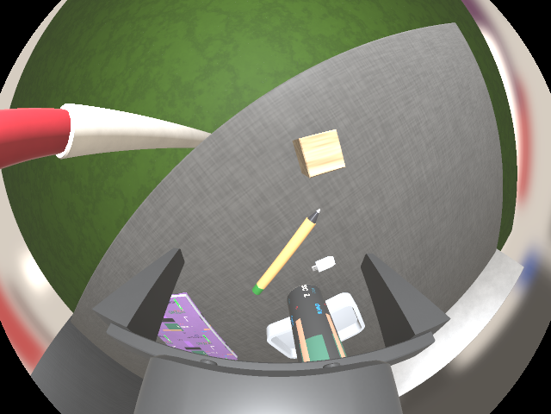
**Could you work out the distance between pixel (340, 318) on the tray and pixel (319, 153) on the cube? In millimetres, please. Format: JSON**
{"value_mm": 289}

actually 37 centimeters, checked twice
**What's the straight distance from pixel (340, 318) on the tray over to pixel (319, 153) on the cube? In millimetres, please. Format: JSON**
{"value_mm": 370}

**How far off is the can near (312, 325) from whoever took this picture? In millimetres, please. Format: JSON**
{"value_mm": 224}

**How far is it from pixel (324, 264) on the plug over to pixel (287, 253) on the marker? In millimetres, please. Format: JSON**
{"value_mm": 72}

